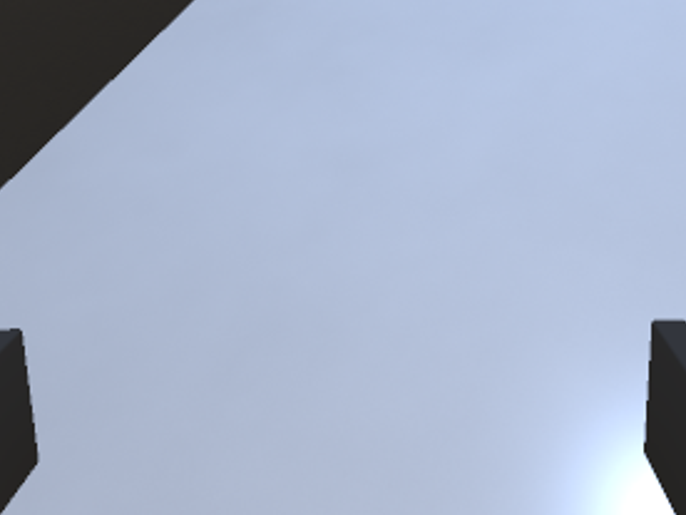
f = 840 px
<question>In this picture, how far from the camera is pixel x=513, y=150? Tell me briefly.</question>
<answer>Approximately 0.24 metres.</answer>
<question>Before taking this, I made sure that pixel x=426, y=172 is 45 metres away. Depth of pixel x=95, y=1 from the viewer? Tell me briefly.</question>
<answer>About 2.417 metres.</answer>
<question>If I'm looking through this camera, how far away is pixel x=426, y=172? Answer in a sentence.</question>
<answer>I think there's been a mix-up: it looks like 0.243 metres, not 45 metres.</answer>
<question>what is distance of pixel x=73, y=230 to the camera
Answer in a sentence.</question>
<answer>Pixel x=73, y=230 sits about 0.271 metres away.</answer>
